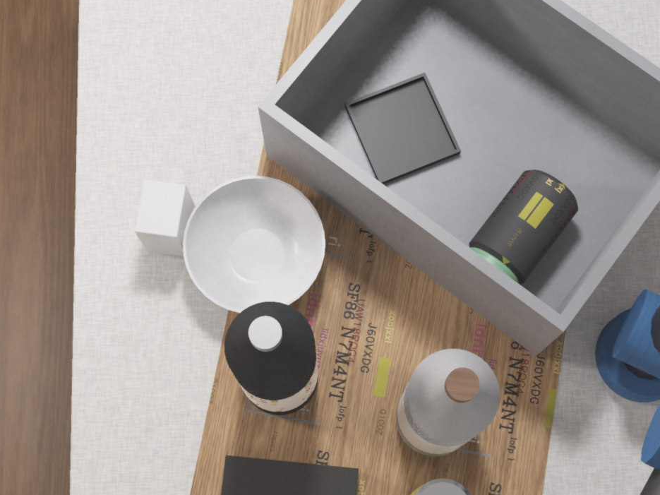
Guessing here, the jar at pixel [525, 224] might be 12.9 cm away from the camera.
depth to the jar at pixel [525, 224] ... 132.6 cm.
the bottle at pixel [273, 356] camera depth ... 109.1 cm.
